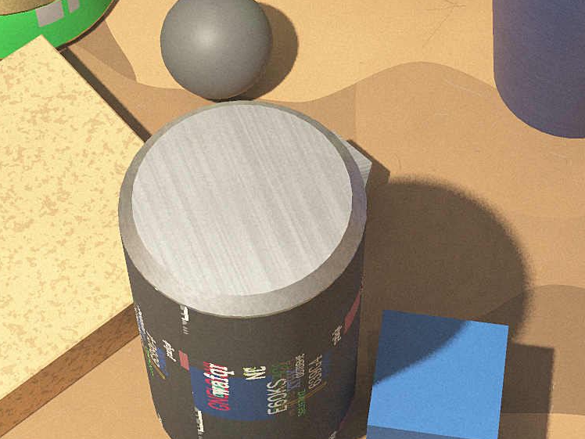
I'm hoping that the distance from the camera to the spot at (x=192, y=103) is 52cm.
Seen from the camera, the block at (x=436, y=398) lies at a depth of 50cm.
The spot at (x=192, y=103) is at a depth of 60cm.
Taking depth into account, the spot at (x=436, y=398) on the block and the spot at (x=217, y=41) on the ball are 15cm apart.
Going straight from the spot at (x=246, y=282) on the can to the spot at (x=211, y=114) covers 5cm.
